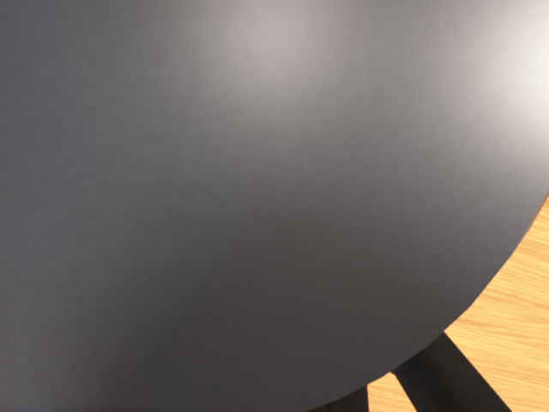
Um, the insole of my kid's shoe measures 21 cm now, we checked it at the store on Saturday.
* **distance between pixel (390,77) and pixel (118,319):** 2.8 cm
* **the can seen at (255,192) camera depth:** 2.3 cm
